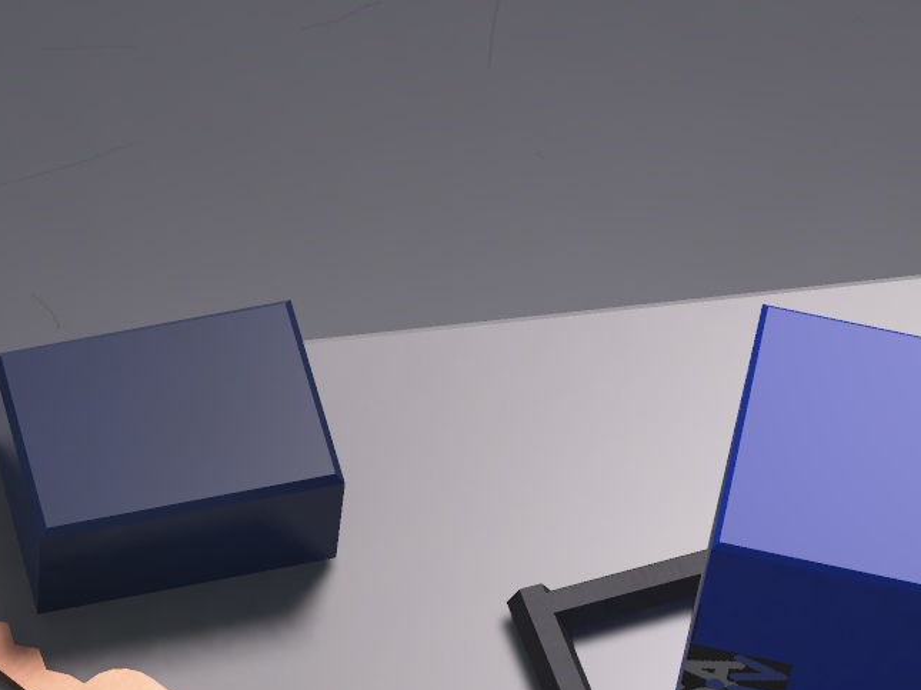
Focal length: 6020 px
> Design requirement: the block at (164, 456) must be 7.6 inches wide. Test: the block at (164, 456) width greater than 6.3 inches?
no
